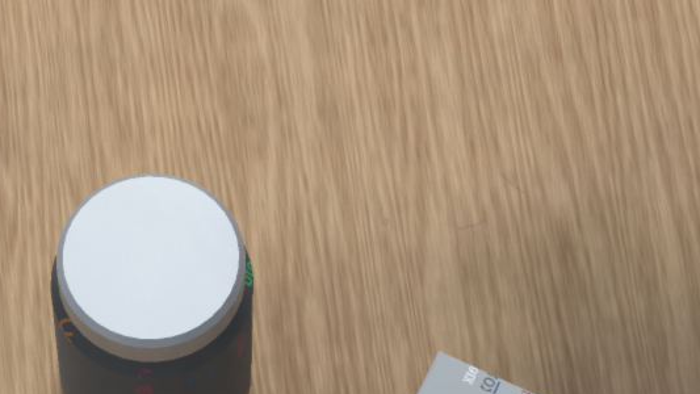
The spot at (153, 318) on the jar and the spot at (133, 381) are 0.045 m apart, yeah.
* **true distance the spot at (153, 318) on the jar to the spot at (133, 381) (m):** 0.045
